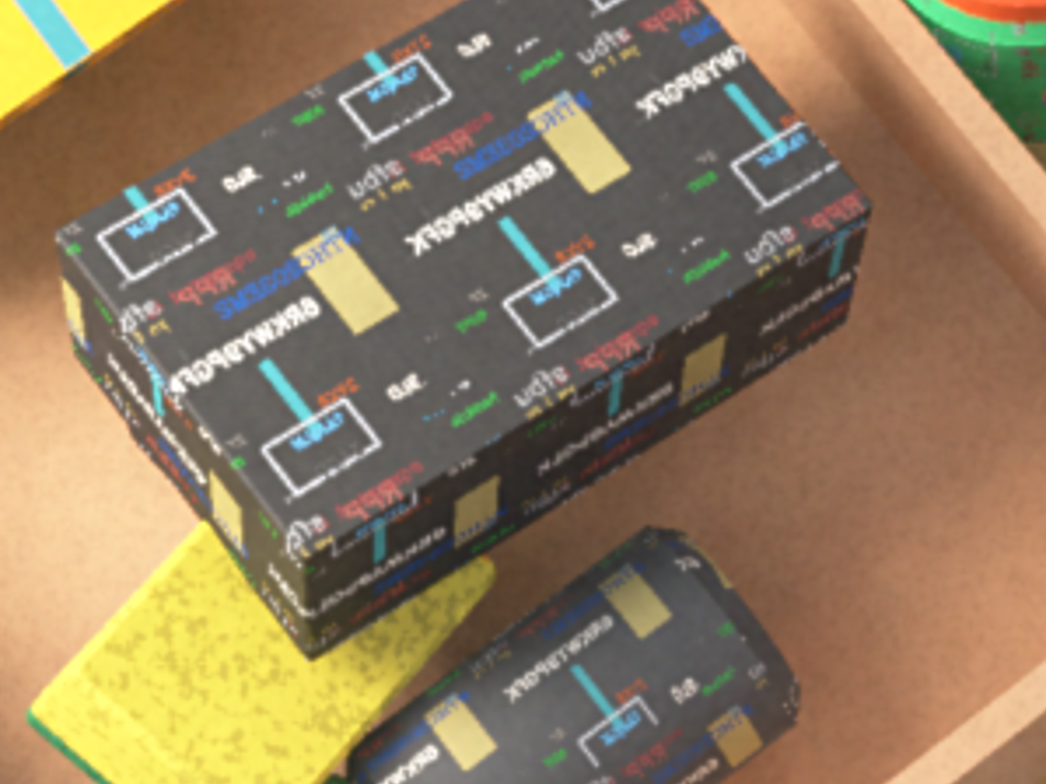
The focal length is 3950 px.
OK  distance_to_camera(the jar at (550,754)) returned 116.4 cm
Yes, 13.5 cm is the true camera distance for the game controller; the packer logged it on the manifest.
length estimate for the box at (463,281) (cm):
20.9
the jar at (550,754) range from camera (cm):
116.4
